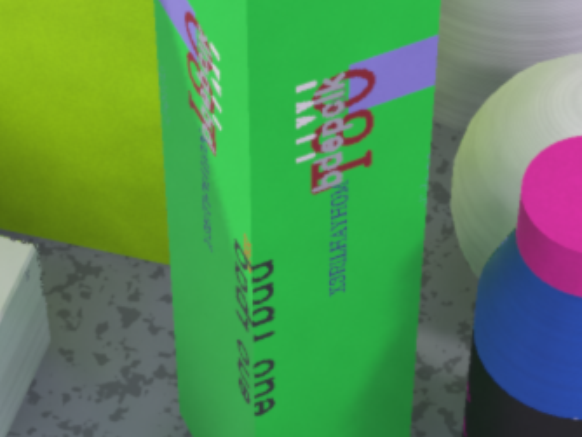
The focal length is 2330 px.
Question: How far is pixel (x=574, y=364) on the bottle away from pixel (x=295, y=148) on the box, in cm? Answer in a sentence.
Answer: In the real scene, pixel (x=574, y=364) on the bottle and pixel (x=295, y=148) on the box are separated by 7.7 cm, point to point.

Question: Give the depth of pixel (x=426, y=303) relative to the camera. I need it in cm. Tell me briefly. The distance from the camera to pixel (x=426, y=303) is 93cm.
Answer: The distance from the camera to pixel (x=426, y=303) is 93 cm.

